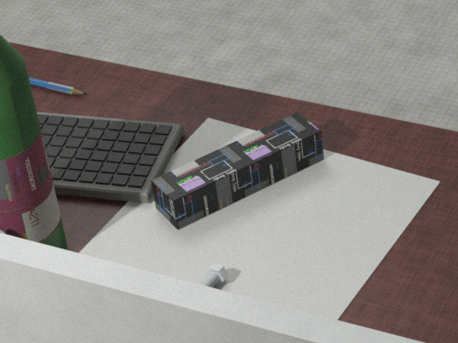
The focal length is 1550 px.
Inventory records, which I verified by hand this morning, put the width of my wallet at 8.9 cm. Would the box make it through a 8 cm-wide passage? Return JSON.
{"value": true}
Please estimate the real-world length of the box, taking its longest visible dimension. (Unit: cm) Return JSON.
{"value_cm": 20}
